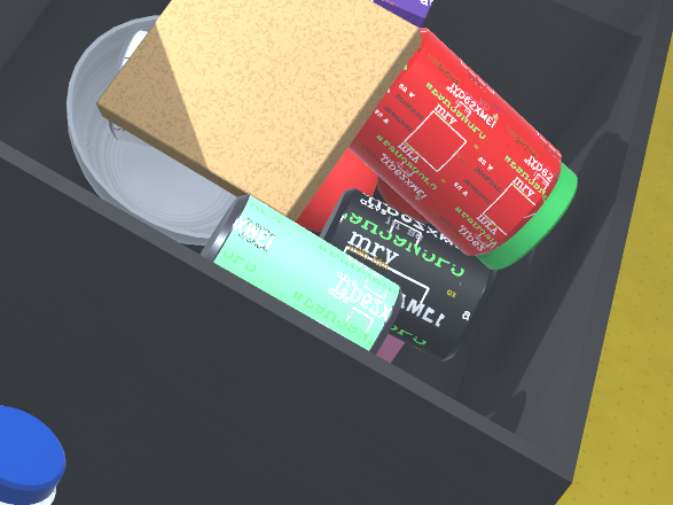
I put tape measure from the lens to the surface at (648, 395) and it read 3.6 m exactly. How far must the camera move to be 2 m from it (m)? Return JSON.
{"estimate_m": 1.6}

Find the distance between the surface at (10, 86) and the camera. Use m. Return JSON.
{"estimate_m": 1.7}

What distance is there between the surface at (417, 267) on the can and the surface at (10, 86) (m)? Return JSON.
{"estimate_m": 0.3}

